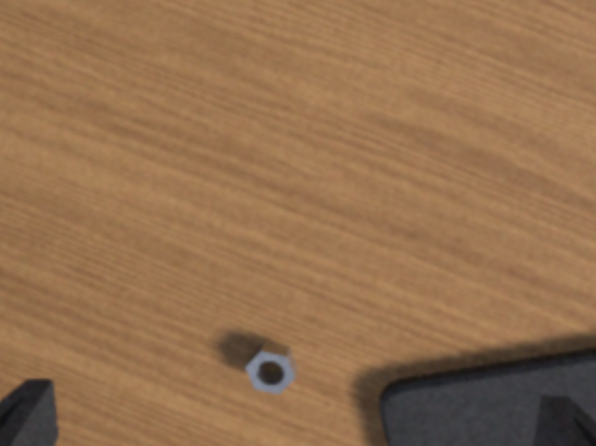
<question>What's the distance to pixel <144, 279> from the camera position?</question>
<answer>29.8 cm</answer>
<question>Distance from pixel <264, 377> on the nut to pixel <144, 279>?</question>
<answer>5.7 cm</answer>
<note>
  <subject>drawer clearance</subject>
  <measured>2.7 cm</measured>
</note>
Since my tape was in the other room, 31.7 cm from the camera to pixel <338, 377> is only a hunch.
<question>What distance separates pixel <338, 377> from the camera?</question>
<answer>30.3 cm</answer>
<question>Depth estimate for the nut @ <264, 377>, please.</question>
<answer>30.1 cm</answer>
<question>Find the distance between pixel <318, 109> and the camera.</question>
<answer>27 cm</answer>
